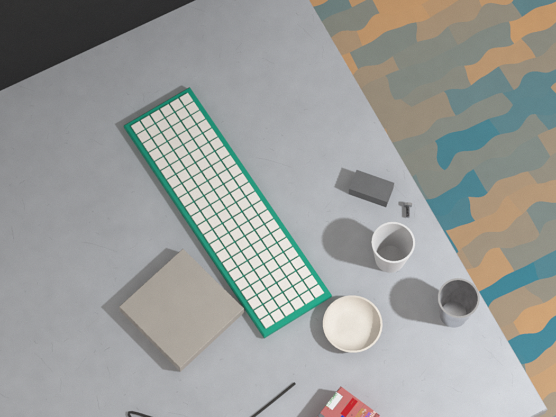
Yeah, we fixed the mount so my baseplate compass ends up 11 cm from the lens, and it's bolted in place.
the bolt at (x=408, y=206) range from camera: 323 cm.
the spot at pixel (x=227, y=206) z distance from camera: 322 cm.
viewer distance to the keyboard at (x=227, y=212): 322 cm.
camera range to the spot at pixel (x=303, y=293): 318 cm.
